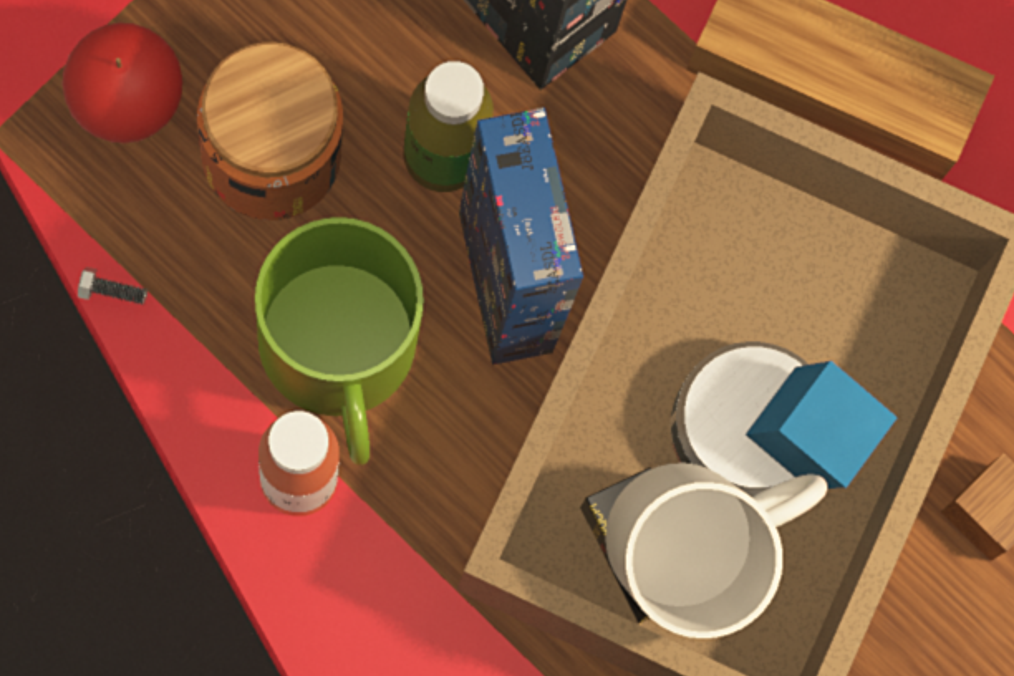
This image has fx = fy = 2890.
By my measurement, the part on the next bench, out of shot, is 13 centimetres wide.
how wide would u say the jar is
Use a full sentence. The jar measures 8 centimetres across.
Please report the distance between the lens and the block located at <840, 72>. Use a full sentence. The camera depth at the block located at <840, 72> is 159 centimetres.
